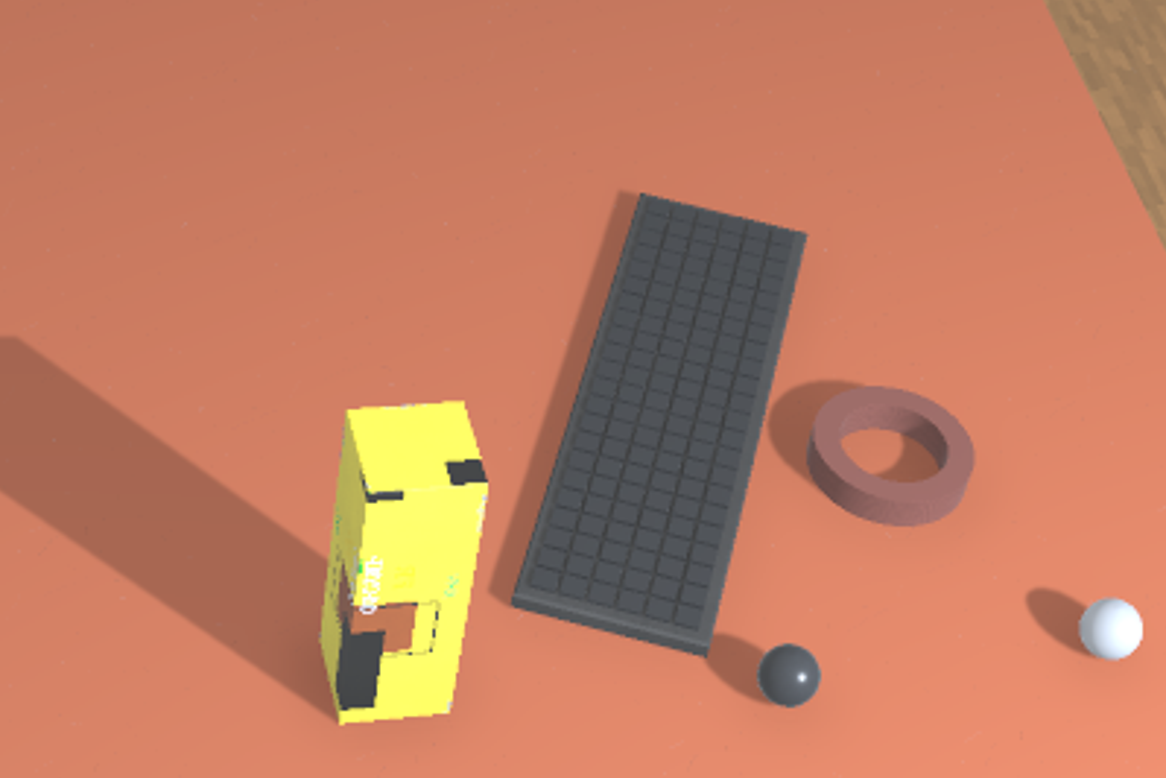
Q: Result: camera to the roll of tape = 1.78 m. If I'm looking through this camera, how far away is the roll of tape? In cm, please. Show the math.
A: Distance = 178.0 cm (as stated)
There's nothing to calculate: the depth is 178.0 cm.
